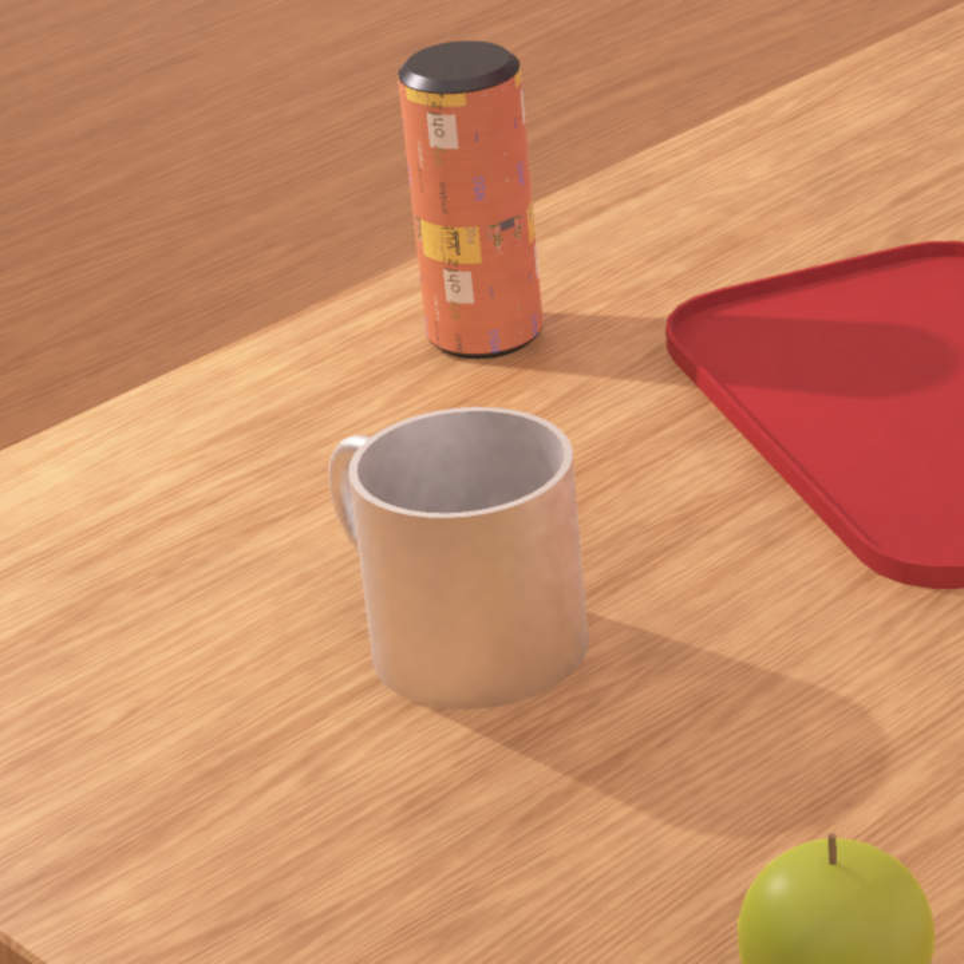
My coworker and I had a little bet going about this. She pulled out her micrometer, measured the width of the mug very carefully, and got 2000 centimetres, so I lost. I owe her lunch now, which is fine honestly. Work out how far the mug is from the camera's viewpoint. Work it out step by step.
2000 centimetres can't be right, so I'll go by the picture.
True size ≈ 8.0 cm
Edges: (361, 568), (579, 548)
Apparent size = √((579 - 361)² + (568 - 548)²) = 219 px
Focal length ≈ 3010 px
Depth = focal length · true size / apparent size = 3010 · 8.0 / 219 = 110.0 cm
